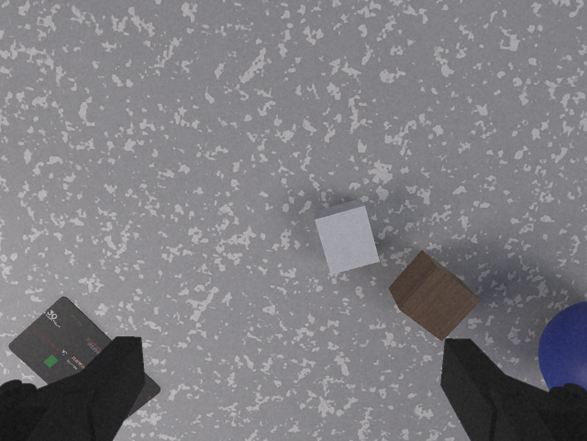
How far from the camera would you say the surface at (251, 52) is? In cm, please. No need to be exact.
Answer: 23cm
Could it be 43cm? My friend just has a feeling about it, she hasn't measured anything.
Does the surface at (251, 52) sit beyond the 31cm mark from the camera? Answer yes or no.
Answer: No
